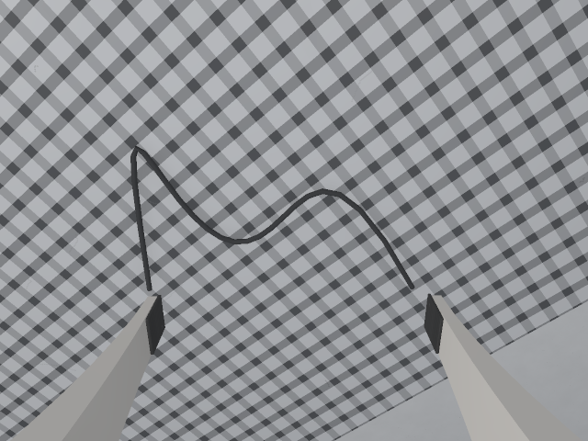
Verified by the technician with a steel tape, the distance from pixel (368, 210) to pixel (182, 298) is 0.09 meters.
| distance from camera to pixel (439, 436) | 0.97 meters |
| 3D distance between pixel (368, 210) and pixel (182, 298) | 0.09 meters |
